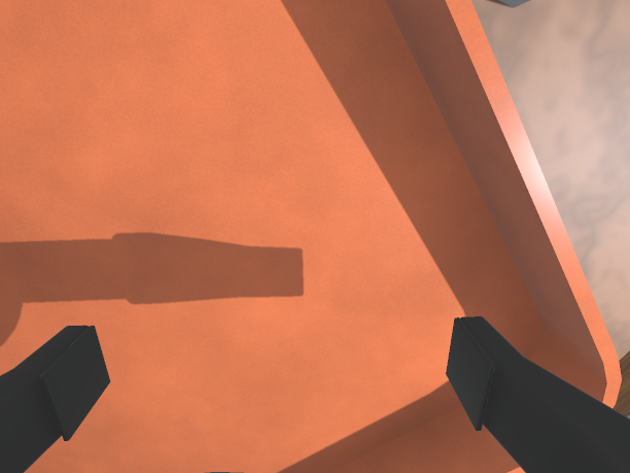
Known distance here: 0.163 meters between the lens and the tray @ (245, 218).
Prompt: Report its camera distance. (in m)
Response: 0.163

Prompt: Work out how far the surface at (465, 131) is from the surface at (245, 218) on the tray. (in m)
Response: 0.102

